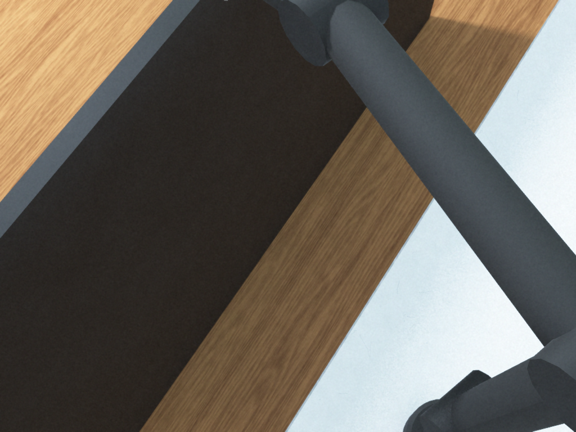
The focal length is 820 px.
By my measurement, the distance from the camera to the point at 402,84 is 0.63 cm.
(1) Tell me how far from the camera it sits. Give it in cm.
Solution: About 49.5 cm, going by the photo. Is 0.63 cm a typo?
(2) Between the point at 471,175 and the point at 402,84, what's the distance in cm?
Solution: 8 cm
